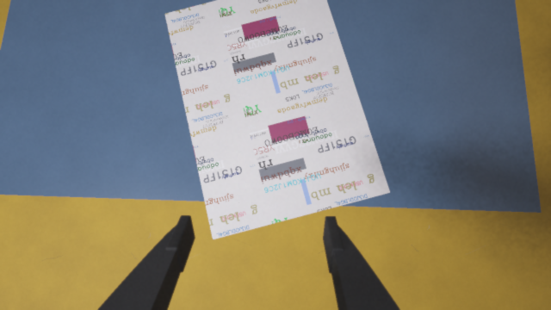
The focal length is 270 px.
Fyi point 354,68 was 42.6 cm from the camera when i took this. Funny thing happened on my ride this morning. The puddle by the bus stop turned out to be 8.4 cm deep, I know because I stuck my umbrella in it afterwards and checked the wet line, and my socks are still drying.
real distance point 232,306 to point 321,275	12.9 cm
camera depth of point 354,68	42.6 cm
